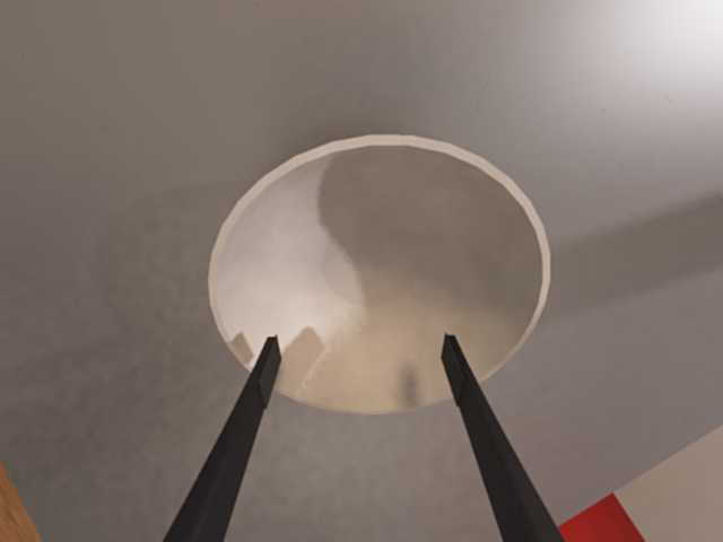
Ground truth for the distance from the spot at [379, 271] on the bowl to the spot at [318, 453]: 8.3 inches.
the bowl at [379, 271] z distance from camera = 6.7 inches
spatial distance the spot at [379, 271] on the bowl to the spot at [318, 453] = 8.3 inches
